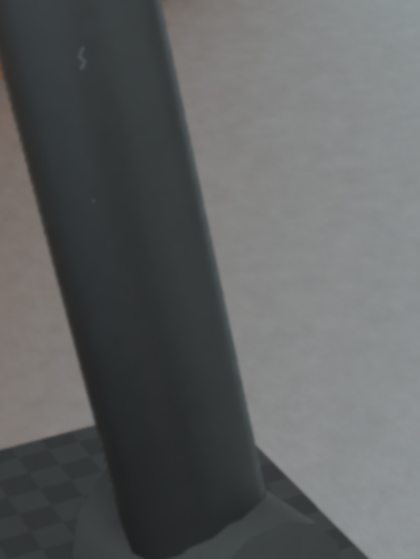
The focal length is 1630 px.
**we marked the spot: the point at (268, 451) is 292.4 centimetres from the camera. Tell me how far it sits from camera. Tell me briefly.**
292.4 centimetres from the camera.

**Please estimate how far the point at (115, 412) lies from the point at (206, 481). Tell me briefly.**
I get 4.4 centimetres.

